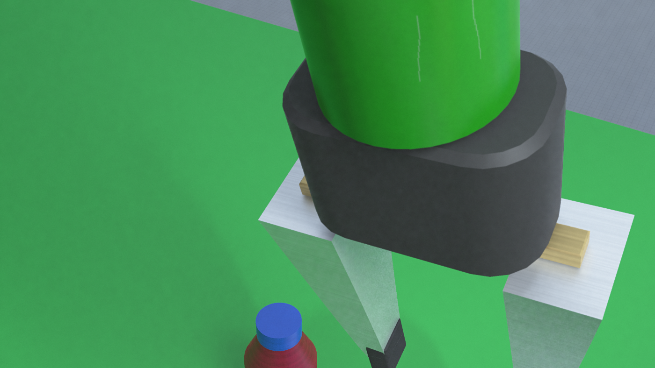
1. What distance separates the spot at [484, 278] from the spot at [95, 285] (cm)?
35.1 cm
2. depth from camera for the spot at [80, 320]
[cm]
65.9 cm
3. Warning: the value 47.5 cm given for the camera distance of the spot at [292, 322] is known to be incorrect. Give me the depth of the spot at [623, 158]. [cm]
83.8 cm
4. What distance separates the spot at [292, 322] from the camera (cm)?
49.9 cm
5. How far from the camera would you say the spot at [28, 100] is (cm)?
91.6 cm
